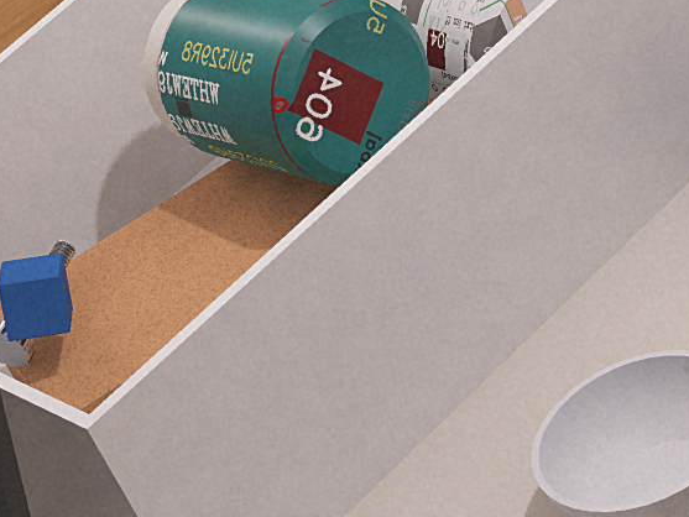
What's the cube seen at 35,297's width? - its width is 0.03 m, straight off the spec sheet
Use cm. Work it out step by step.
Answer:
Actual span = 3.0 cm (your figure)
No estimate is needed, so the answer is 3.0 cm.
